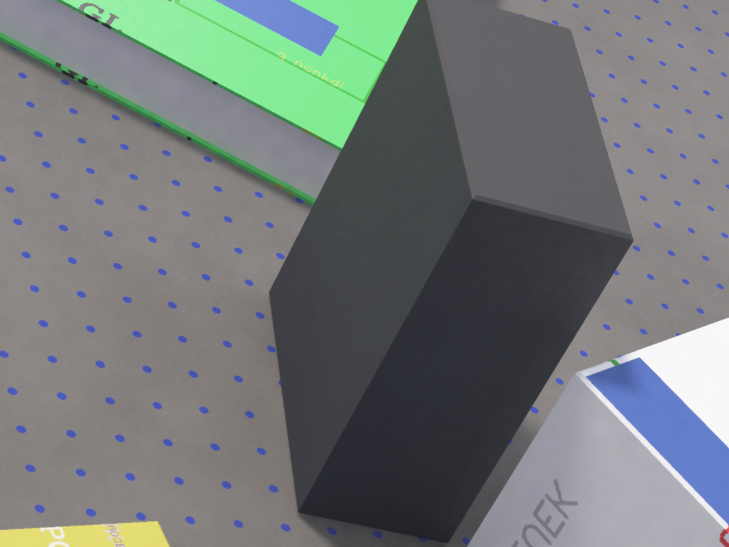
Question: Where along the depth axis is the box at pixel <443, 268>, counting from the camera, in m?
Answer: Around 0.546 meters

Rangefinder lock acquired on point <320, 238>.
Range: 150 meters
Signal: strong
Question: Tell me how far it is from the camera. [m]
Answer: 150 meters can't be right. It looks like about 0.62 meters.

